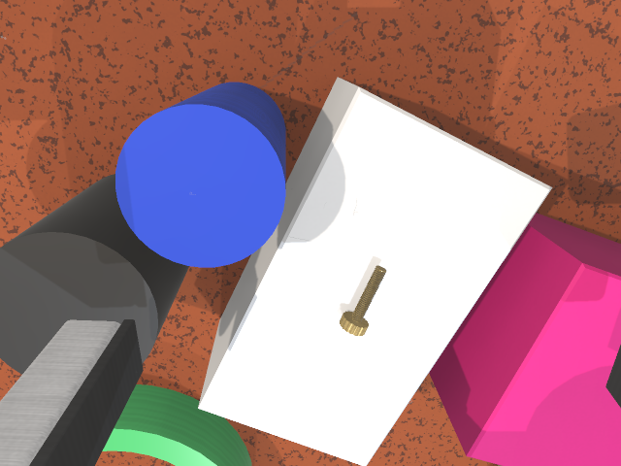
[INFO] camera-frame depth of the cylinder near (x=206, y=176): 0.091 m
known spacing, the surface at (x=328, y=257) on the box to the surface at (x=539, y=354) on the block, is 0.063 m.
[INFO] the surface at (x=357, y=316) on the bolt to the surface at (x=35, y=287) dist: 0.083 m
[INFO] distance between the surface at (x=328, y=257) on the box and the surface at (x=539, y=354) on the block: 0.063 m
